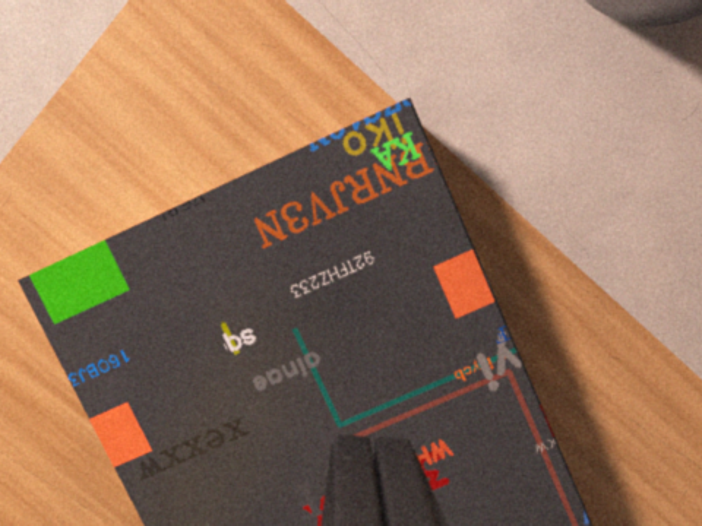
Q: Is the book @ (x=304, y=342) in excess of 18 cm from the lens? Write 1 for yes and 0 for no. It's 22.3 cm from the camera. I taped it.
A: 1
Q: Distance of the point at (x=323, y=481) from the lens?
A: Approx. 23 cm.
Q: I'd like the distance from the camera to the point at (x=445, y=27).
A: Approx. 24.1 cm.
